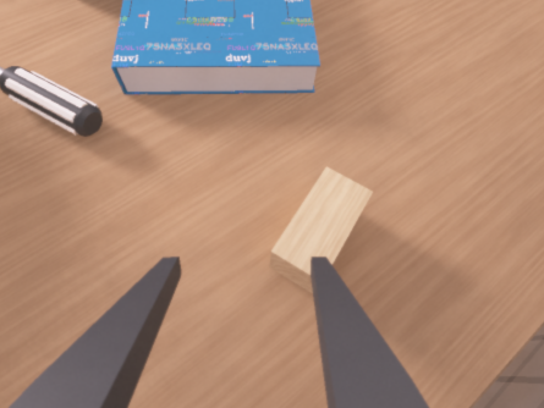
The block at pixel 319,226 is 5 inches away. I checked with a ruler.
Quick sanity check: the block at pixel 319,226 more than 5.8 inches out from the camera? no
